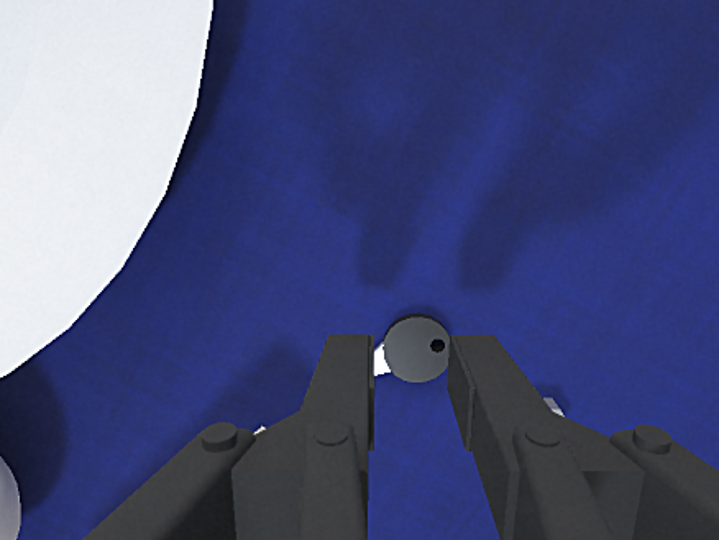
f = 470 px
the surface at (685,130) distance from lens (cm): 11.6
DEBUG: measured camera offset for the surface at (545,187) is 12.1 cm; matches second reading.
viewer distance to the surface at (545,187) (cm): 12.1
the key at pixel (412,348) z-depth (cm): 12.9
